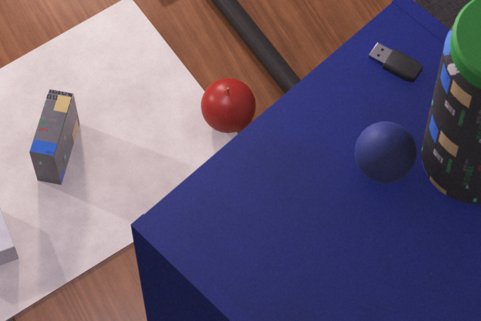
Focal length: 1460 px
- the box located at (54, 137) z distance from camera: 160.5 centimeters
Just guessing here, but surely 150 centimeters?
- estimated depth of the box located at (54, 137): 160.5 centimeters
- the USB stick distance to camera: 98.3 centimeters
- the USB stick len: 3.6 centimeters
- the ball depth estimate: 91.7 centimeters
